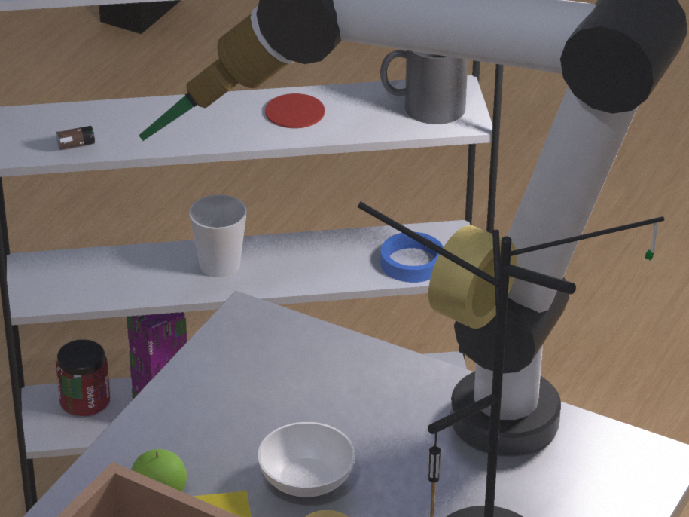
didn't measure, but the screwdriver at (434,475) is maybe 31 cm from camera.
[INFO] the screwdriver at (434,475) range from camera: 225 cm.
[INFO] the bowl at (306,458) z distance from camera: 257 cm.
